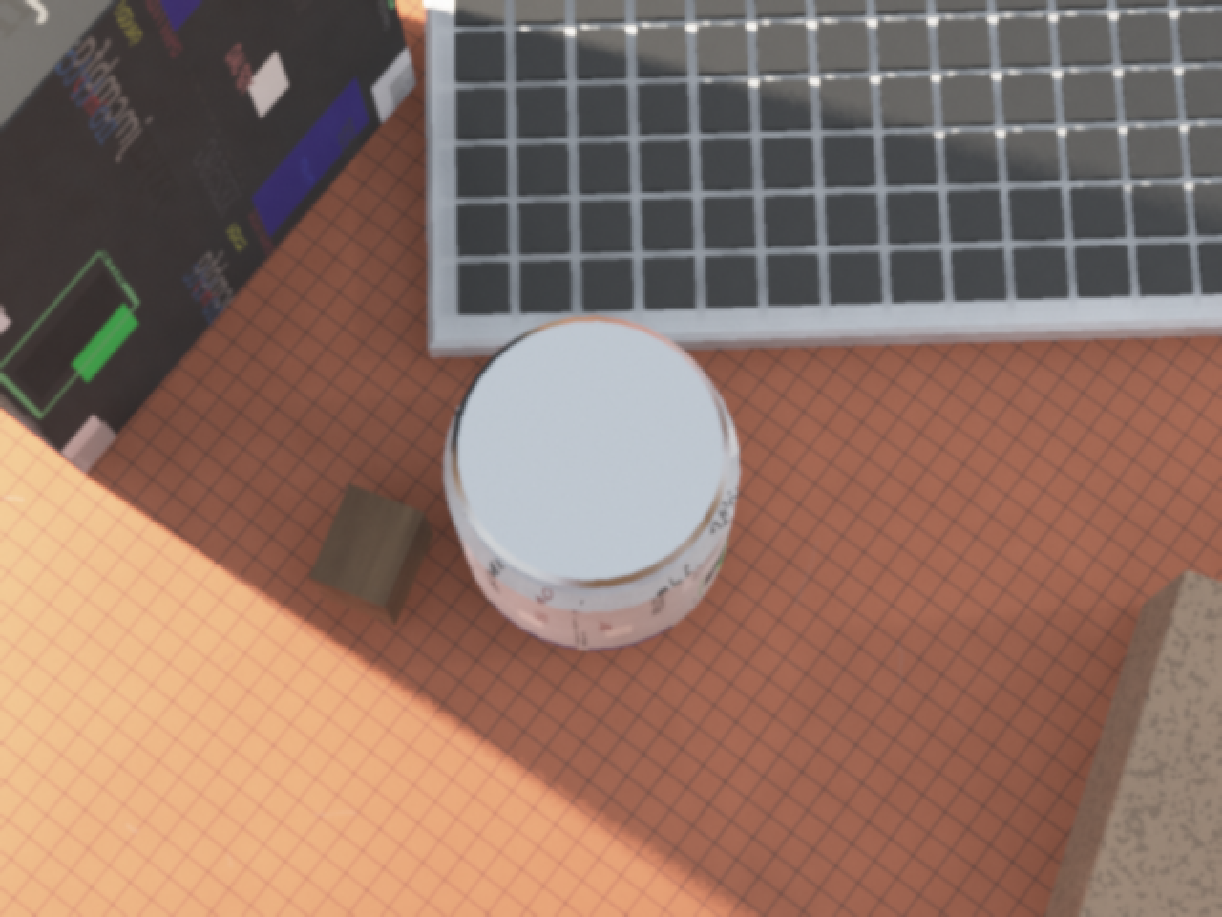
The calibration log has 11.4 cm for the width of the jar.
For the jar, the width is 11.4 cm.
